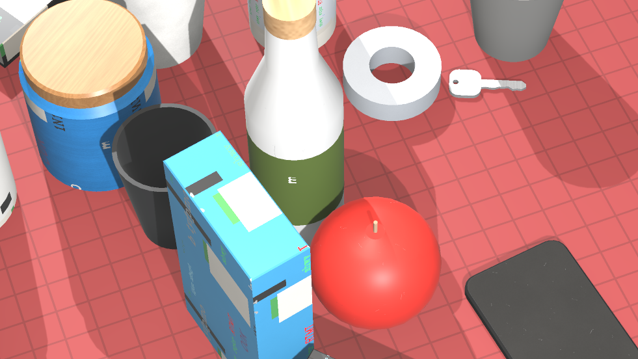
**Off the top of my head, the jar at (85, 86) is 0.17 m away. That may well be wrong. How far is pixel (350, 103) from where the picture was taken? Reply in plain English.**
I'd say 1.22 m.

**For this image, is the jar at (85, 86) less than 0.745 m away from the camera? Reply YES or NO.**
NO

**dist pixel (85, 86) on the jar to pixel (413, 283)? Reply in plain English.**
About 0.239 m.

